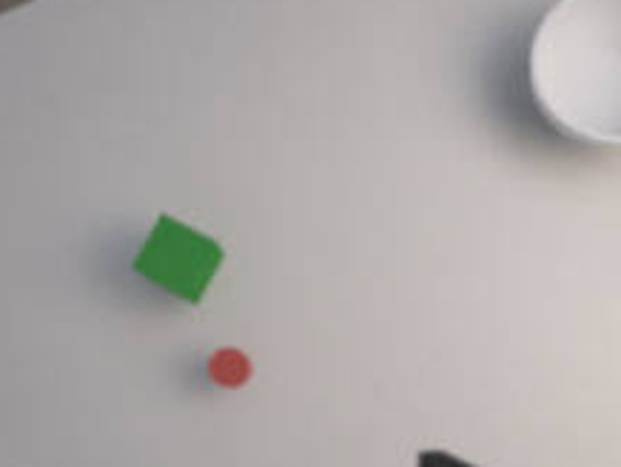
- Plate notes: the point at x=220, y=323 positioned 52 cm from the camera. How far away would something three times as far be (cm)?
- 156 cm.
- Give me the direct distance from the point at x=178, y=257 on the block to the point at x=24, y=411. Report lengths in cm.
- About 18.1 cm.
